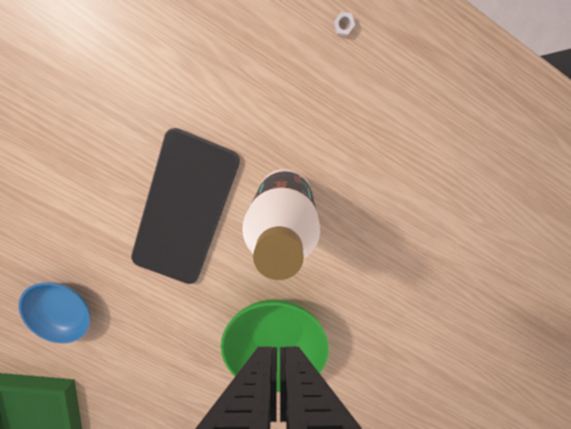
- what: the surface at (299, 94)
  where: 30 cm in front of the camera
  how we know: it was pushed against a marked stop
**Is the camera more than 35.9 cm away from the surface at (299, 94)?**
No.

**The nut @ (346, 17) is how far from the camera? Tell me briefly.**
Depth: 27.4 cm.

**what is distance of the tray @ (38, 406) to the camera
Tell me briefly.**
The depth is 42.4 cm.

